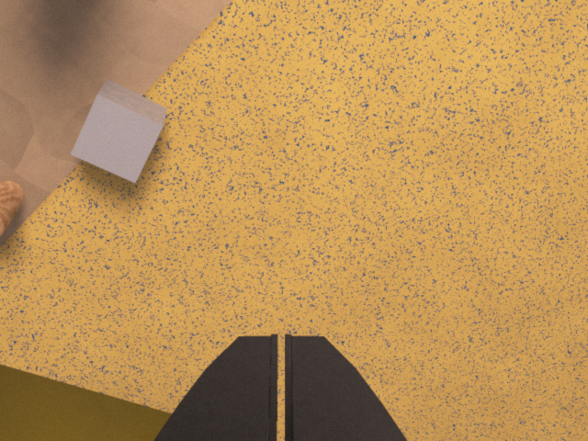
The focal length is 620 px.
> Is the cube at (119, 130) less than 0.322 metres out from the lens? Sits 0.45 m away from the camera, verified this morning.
no
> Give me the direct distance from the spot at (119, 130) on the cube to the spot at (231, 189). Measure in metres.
0.12 metres
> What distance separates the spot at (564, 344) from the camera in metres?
0.663 metres
